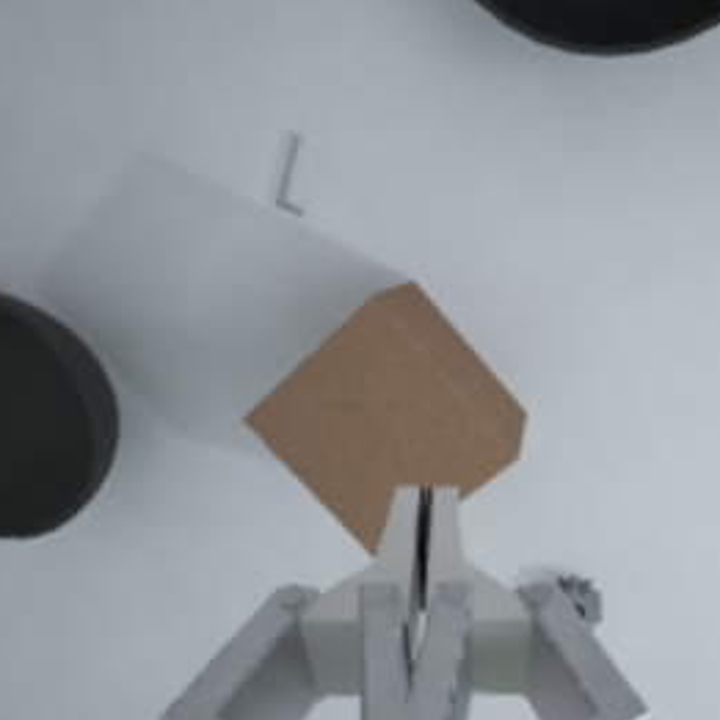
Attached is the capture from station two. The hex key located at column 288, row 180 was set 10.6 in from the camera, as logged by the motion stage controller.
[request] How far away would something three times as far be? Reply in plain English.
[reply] Going by the figure you gave, it's 31.8 in.
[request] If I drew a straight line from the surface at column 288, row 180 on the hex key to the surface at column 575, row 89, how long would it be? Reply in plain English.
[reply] I get 4.5 in.
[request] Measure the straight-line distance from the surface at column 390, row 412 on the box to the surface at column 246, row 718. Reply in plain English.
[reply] It comes to 5.5 in.
